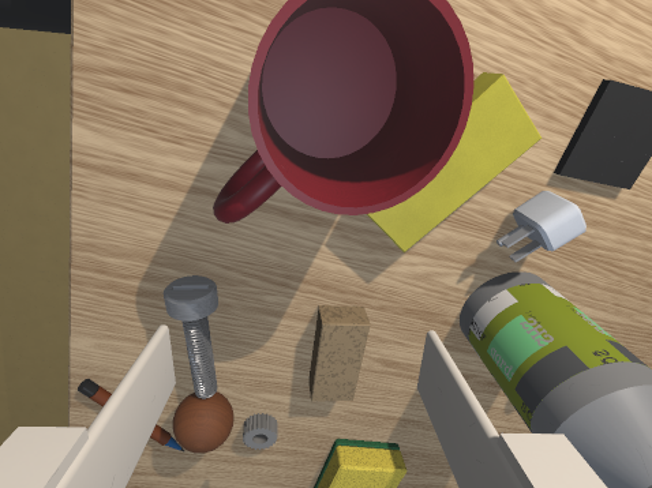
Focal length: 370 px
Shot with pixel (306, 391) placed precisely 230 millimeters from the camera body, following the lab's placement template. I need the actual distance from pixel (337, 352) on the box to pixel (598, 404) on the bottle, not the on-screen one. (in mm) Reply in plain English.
The straight-line distance between pixel (337, 352) on the box and pixel (598, 404) on the bottle is 111 millimeters.
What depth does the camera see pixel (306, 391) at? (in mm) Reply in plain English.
The distance from the camera to pixel (306, 391) is 230 millimeters.
